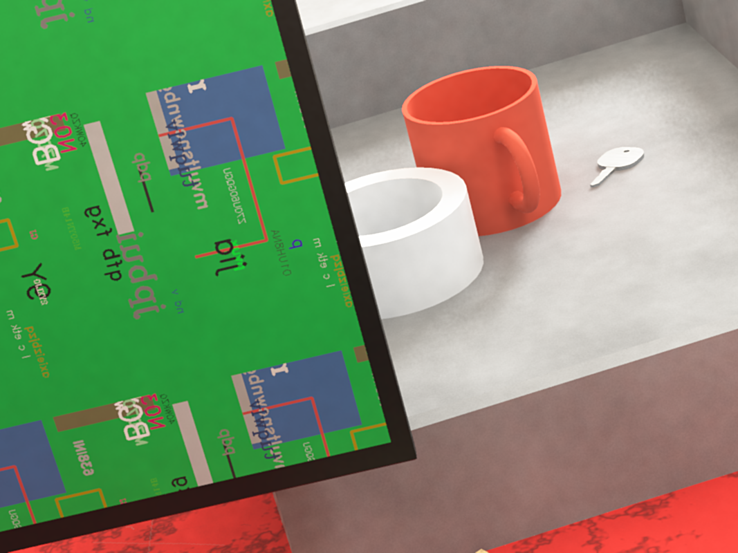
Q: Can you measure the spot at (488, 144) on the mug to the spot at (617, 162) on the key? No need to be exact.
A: 11 cm.
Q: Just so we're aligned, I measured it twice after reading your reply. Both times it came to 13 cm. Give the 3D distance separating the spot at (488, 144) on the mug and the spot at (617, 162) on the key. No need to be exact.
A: 13 cm.
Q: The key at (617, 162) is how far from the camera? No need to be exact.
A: 171 cm.
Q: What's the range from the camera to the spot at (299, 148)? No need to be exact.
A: 108 cm.
